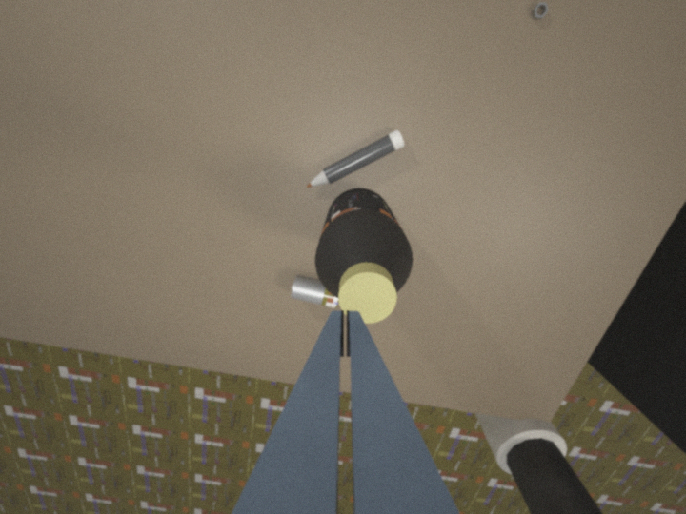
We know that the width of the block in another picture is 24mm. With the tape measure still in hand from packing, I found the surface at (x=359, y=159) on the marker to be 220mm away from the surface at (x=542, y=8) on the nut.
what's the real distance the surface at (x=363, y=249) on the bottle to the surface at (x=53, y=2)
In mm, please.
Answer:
395
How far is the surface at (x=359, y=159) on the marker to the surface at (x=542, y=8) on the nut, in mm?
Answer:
220
